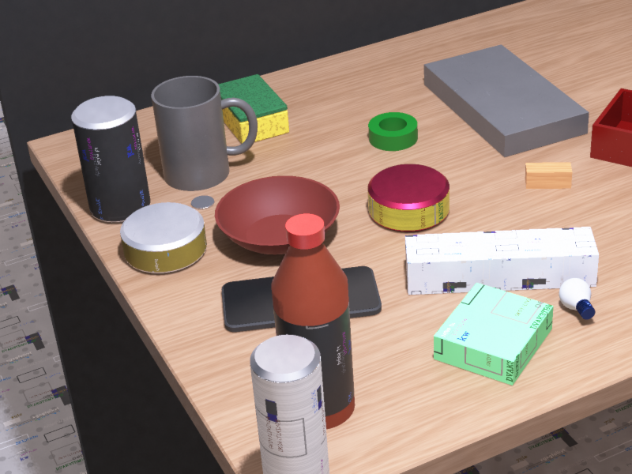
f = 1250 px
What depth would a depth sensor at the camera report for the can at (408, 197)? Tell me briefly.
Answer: 1278 mm.
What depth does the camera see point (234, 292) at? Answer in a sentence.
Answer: Its depth is about 1210 mm.
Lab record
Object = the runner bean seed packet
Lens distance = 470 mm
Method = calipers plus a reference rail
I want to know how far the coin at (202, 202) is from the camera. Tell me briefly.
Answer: 1356 mm or so.
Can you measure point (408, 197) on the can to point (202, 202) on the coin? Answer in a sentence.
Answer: They're about 231 mm apart.
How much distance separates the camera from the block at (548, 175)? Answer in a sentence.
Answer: Its depth is about 1330 mm.
